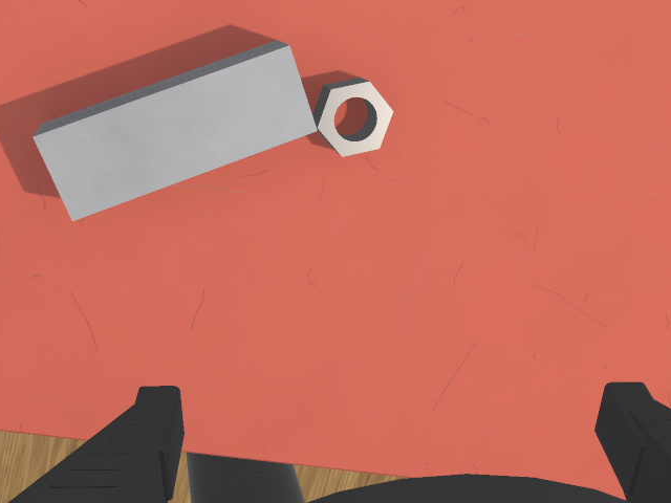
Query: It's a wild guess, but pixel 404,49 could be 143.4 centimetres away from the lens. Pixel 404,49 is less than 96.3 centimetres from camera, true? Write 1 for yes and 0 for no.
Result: 1
